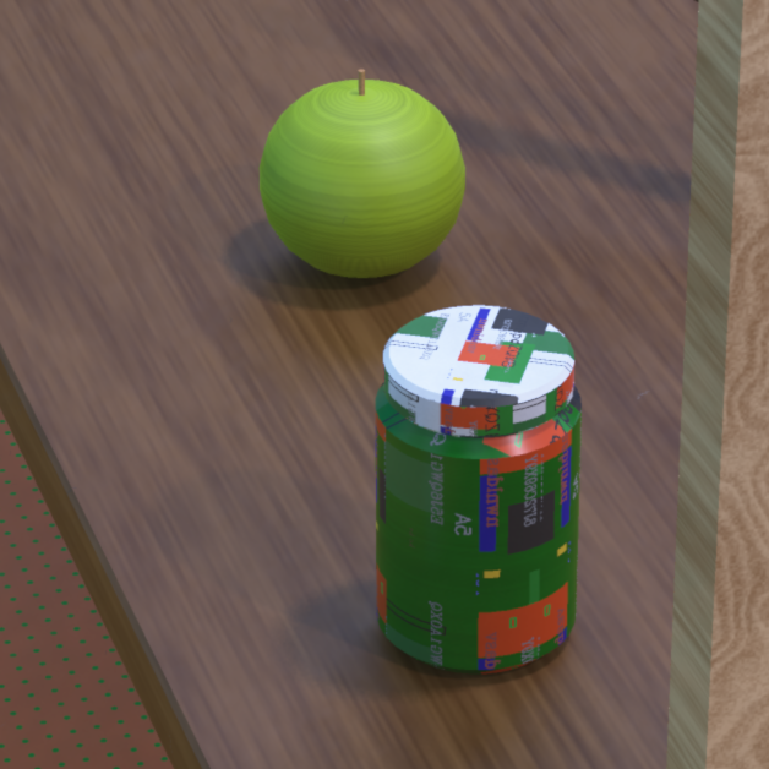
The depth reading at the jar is 1.3 meters.
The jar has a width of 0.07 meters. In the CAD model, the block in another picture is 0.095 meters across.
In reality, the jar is 0.07 meters wide.
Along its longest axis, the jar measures 0.13 meters.
